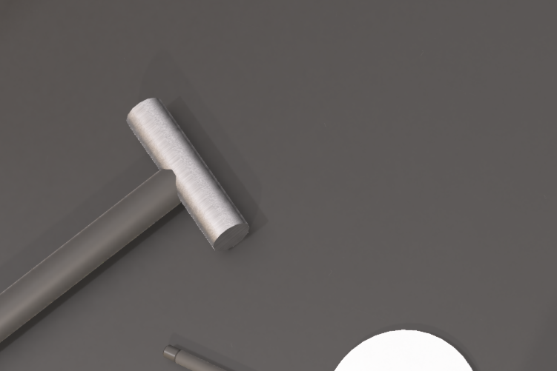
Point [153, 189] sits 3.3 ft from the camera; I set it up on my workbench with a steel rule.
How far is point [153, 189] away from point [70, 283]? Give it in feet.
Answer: Straight line: 0.2 ft.
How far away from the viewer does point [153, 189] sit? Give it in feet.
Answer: The depth is 3.3 ft.
